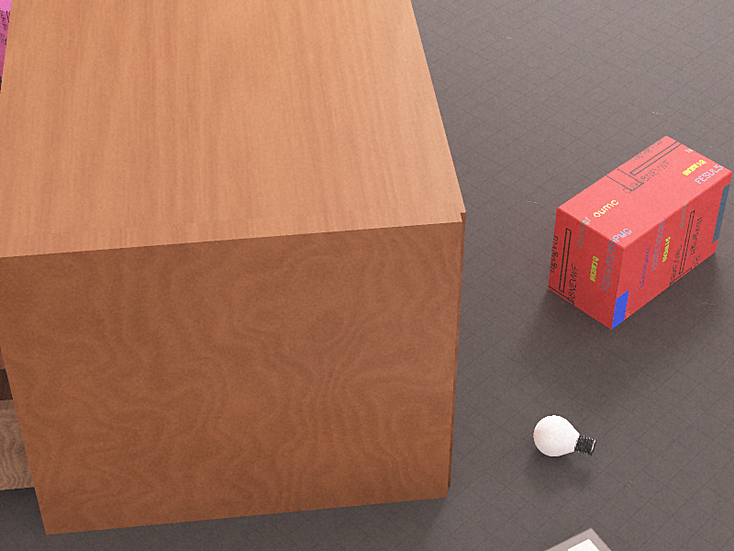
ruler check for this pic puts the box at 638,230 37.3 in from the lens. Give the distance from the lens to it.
37.3 in
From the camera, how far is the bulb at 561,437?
about 34.8 in
